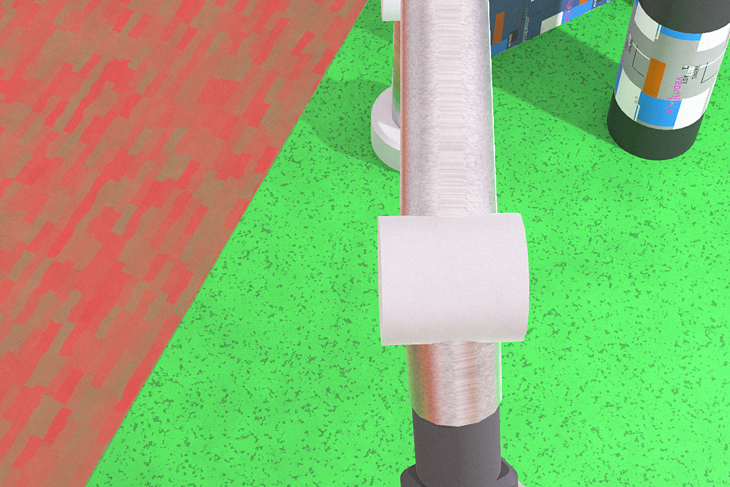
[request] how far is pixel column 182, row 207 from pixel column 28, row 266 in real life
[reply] roughly 26.1cm
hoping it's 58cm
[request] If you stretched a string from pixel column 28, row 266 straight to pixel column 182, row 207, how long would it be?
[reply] Around 26.1cm.
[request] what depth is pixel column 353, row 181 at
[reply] Maybe 107.1cm.
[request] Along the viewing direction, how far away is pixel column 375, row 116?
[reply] Approximately 106.5cm.
